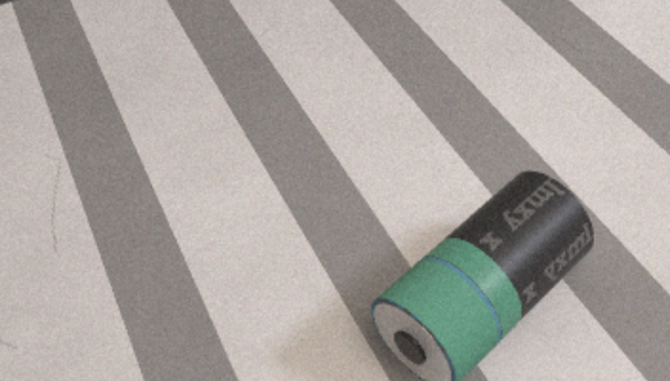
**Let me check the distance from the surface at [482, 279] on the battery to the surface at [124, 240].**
111 millimeters

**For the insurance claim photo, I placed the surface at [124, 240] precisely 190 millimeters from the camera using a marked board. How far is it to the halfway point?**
95 millimeters

